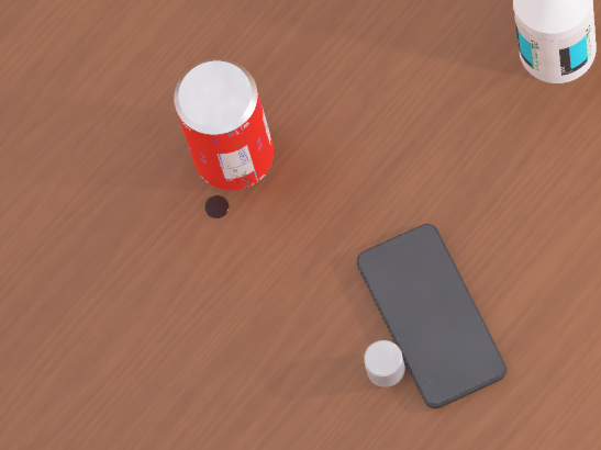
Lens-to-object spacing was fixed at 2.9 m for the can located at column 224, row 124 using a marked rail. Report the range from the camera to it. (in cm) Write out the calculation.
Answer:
Distance from the camera ≈ 290.0 cm (from the question)
Answer: 290.0 cm
